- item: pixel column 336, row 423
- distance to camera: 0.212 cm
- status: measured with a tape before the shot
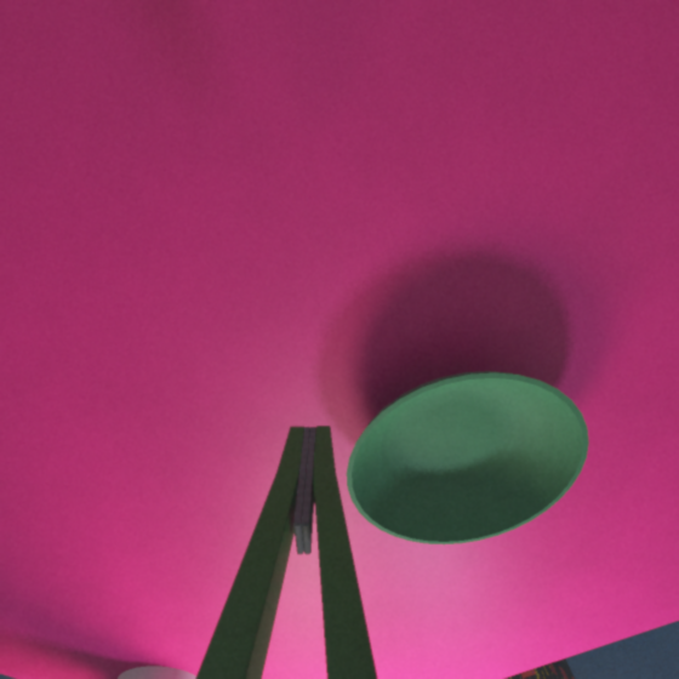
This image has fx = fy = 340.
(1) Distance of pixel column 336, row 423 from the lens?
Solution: 0.212 cm can't be right. It looks like about 0.212 m.
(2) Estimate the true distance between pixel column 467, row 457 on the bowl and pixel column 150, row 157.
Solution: 0.237 m
